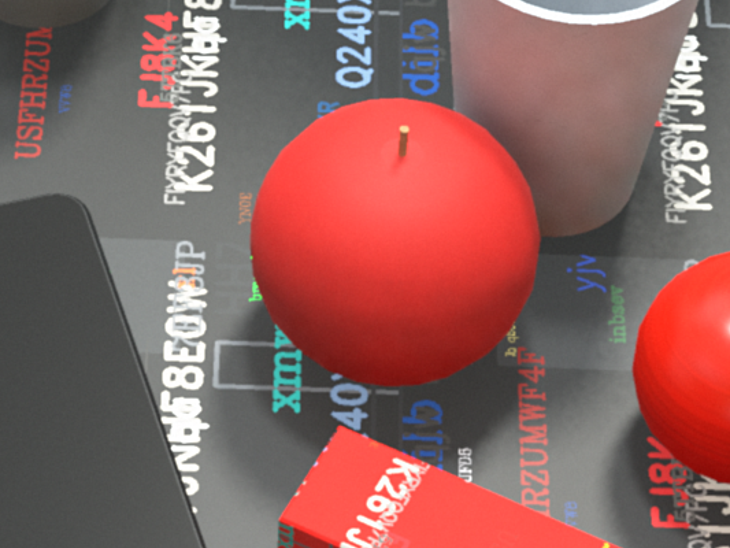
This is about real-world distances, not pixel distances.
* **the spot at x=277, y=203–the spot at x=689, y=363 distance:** 12.3 centimetres.
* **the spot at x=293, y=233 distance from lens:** 94.2 centimetres.
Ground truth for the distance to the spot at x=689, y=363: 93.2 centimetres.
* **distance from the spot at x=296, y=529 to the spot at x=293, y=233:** 8.9 centimetres.
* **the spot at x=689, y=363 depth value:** 93.2 centimetres.
